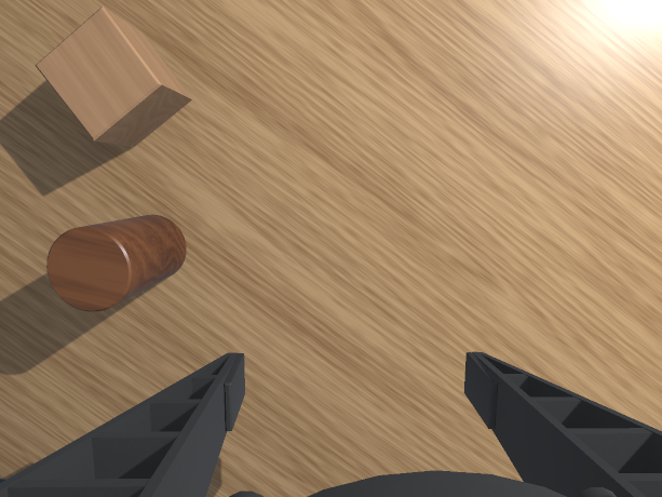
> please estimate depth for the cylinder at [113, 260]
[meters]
Approximately 0.166 m.
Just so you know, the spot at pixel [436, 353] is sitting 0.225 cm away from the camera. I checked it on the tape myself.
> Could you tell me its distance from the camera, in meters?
0.225 cm can't be right. It looks like about 0.225 m.
